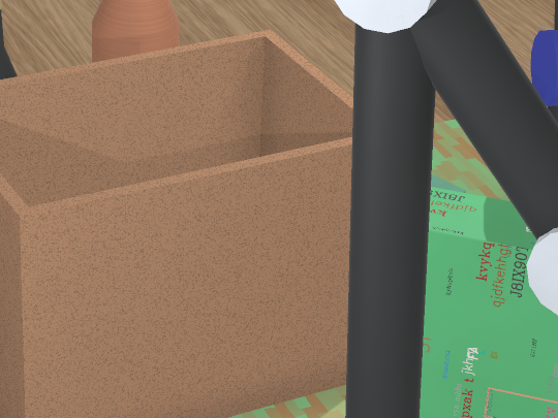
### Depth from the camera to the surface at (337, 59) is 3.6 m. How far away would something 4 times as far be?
14.4 m

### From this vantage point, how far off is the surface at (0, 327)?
1.18 m

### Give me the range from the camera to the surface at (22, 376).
1.17 m

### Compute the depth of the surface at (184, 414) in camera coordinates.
1.24 m

